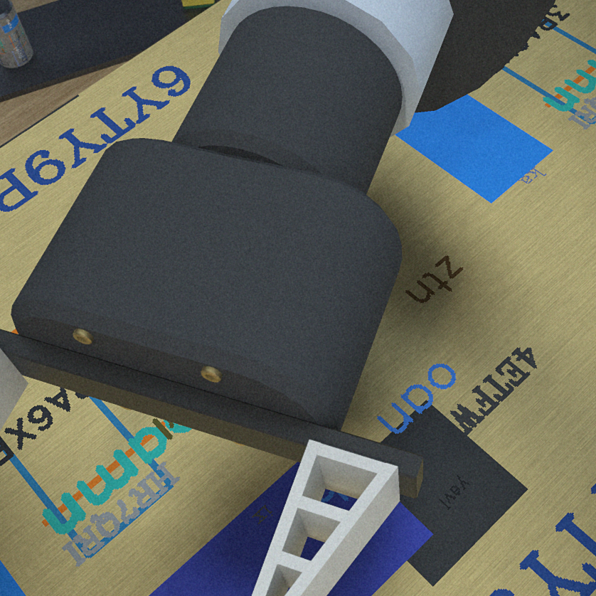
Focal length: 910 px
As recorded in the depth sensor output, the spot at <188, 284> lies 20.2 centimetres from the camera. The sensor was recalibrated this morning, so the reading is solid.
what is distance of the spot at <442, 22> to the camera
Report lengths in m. 0.265 meters
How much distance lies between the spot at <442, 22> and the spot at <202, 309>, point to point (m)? 0.124 meters
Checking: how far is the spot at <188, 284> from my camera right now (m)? 0.202 meters
